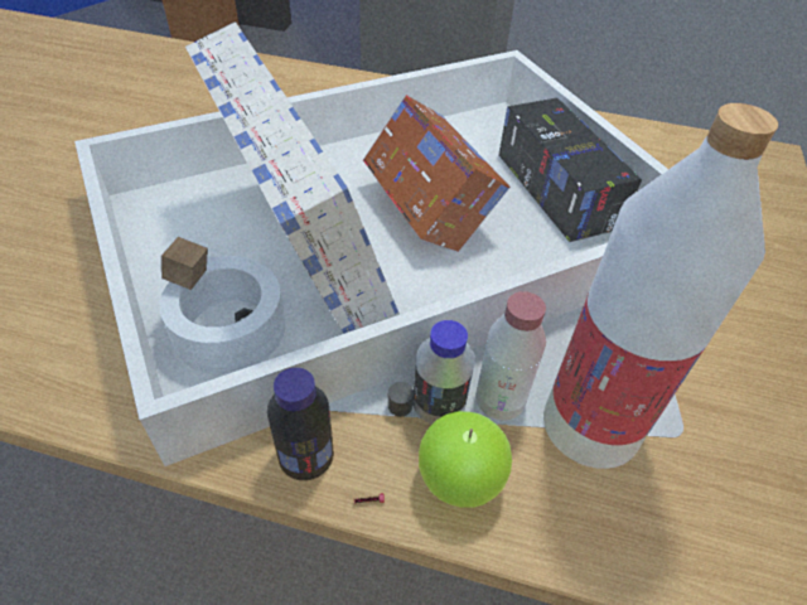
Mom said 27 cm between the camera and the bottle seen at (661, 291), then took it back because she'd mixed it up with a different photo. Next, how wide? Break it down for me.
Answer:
Distance from the camera ~ 39.1 cm
Endpoints: (607, 244), (723, 320)
Size in pixels = sqrt((723 - 607)**2 + (320 - 244)**2) = 139 px
Focal length ~ 610 px
True size = distance from the camera * size in pixels / focal length = 39.1 * 139 / 610 = 8.9 cm
